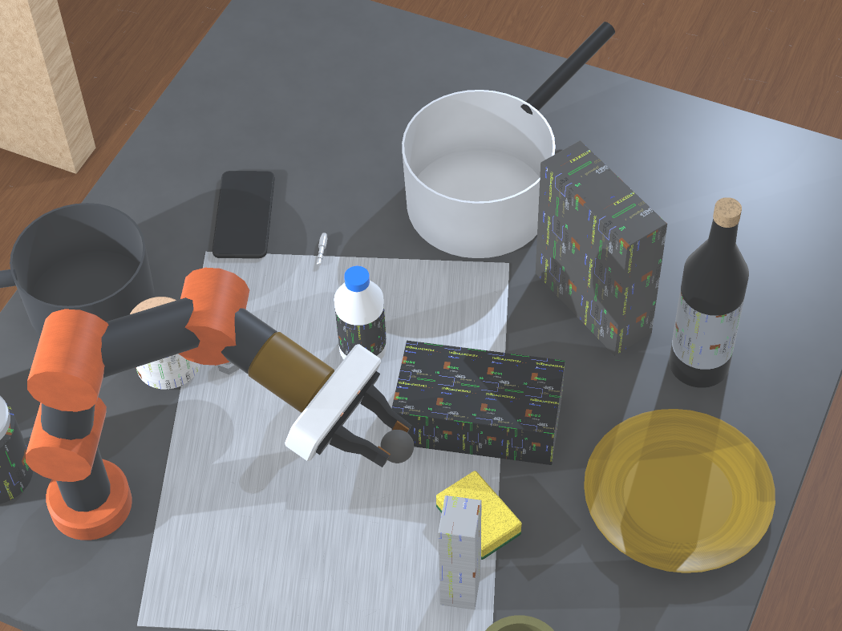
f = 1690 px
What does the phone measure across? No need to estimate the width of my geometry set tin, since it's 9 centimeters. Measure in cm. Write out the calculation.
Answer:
Depth: about 228.0 cm
Edge pixels: (217, 211), (269, 217)
Size in the image = sqrt((269 - 217)^2 + (217 - 211)^2) = 52 px
Physical size = depth * size in the image / focal length = 228.0 * 52 / 1690 = 7.0 cm
